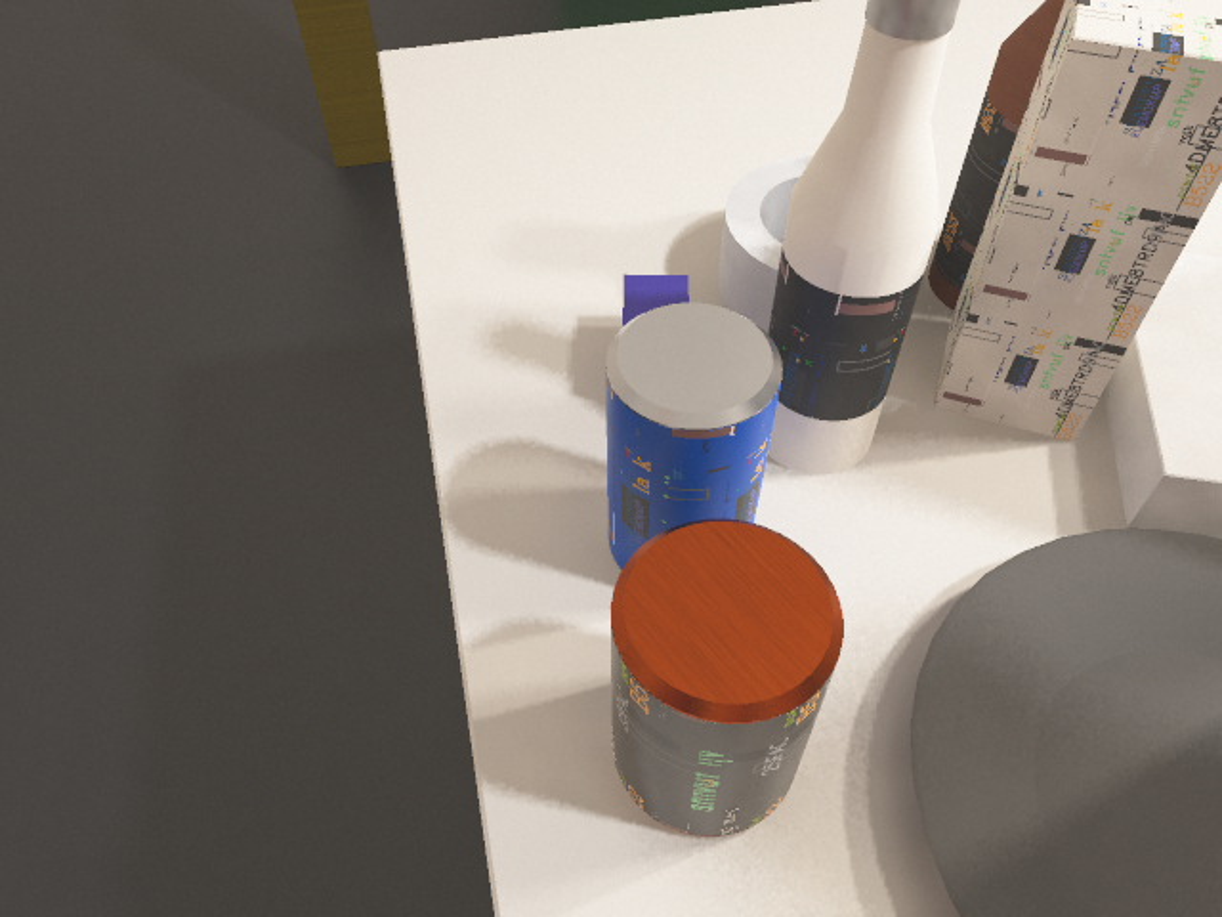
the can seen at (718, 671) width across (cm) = 6.9
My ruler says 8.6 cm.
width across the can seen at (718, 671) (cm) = 8.6
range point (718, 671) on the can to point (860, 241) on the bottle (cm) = 22.1
